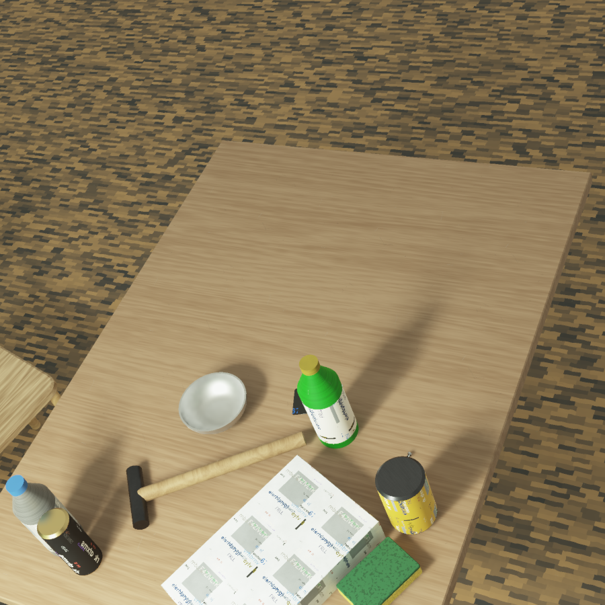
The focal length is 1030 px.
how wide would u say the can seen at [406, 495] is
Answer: 0.07 metres
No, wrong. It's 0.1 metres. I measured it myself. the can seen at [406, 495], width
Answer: 0.1 metres
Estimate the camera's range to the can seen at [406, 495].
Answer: 2.01 metres
